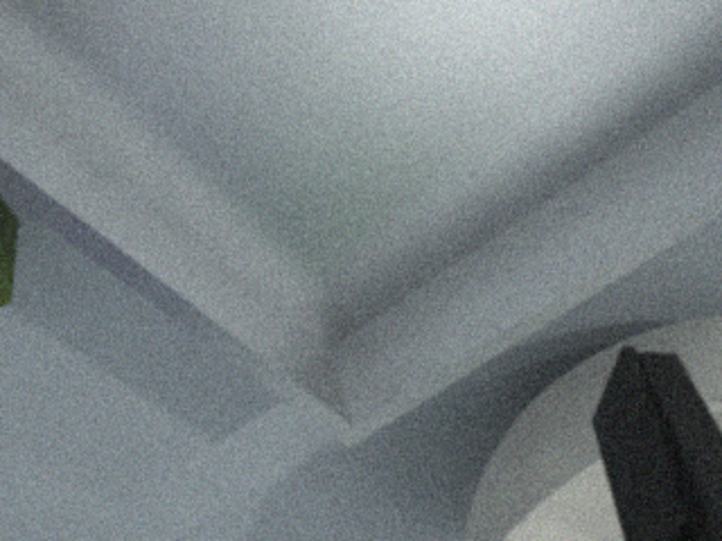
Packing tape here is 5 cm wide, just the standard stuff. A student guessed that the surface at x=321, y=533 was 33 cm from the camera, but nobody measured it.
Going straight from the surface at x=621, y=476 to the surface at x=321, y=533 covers 27.9 cm.
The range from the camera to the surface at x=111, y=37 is 21.7 cm.
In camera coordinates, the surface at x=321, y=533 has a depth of 37.3 cm.
